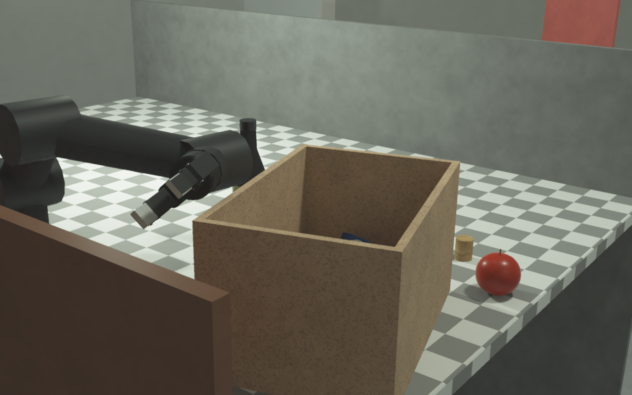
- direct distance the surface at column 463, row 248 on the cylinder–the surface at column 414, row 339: 16 in.
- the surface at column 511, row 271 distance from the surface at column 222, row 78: 55 in.
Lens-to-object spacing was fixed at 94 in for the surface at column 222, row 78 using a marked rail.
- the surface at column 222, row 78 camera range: 94 in.
